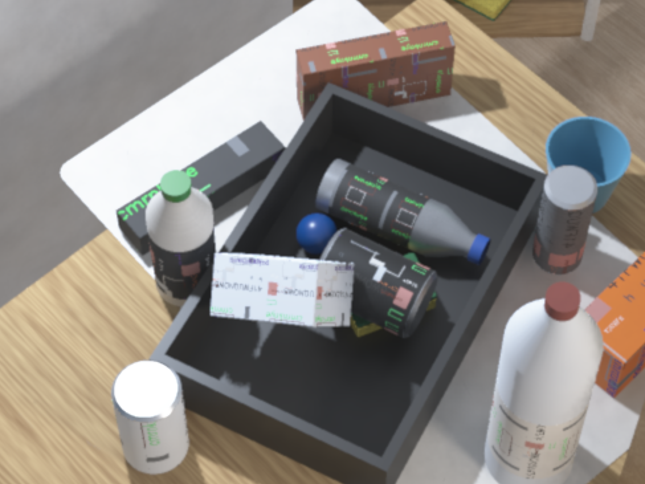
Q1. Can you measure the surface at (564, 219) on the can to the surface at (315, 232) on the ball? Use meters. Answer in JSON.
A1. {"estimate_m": 0.26}

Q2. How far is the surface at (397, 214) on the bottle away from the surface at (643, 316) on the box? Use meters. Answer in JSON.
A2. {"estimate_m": 0.27}

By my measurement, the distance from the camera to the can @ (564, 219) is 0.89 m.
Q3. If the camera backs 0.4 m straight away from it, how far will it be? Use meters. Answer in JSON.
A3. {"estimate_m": 1.29}

